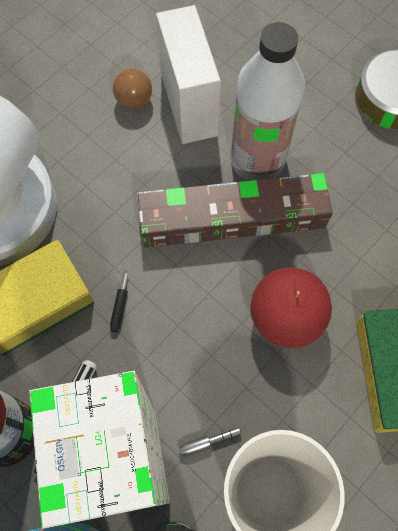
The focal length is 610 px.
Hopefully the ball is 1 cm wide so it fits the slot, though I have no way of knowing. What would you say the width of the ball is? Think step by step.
Depth ≈ 65.1 cm
Opposite edges: (118, 74), (146, 103)
Span in pixels = sqrt((146 - 118)^2 + (103 - 74)^2) = 40 px
Physical span = depth * span in pixels / focal length = 65.1 * 40 / 610 = 4.3 cm
